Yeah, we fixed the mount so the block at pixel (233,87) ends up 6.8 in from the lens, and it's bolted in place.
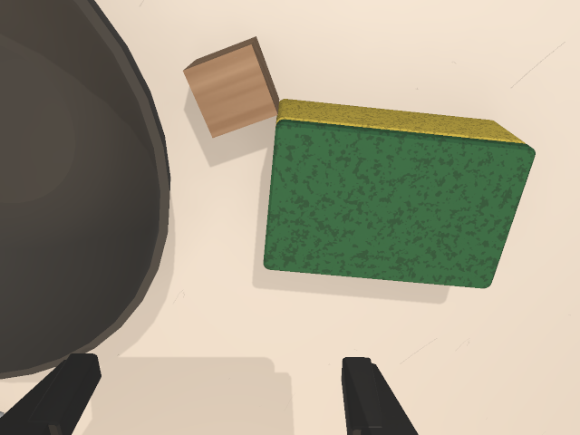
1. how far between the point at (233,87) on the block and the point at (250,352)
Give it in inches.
Approximately 5.8 in
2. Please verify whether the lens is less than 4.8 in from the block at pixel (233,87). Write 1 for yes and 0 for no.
0
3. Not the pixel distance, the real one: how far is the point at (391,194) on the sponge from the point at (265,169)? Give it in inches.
Approximately 2.4 in
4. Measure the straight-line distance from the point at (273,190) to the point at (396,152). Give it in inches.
Approximately 1.8 in
